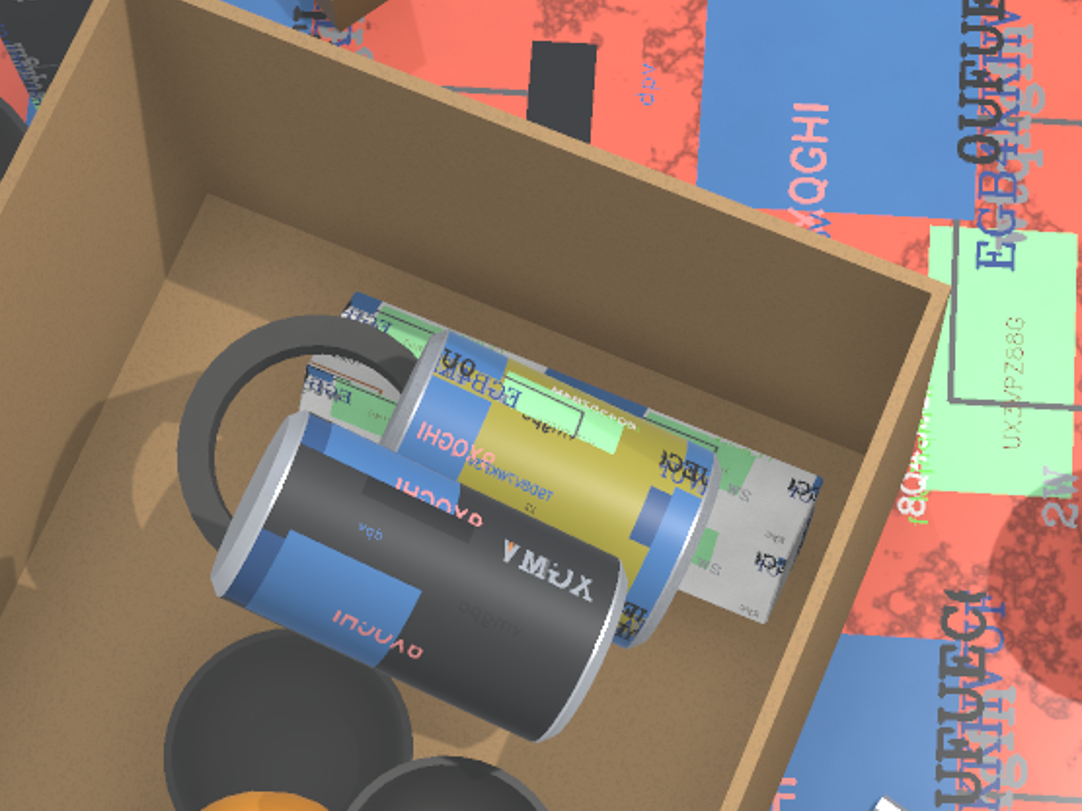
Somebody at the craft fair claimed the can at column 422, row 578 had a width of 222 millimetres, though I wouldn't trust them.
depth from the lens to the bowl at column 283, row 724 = 1273 millimetres
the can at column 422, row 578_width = 65 millimetres
